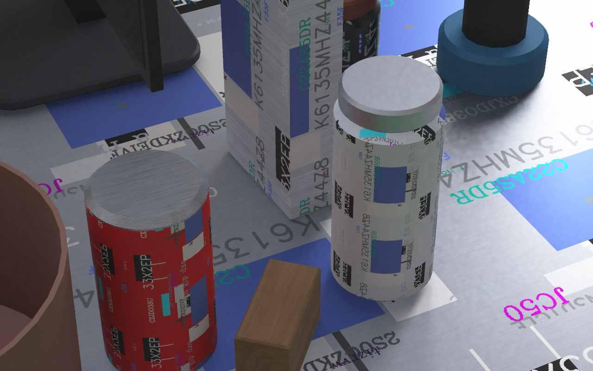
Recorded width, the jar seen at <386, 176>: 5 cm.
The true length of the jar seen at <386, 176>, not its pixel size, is 12 cm.
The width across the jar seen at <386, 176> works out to 5 cm.
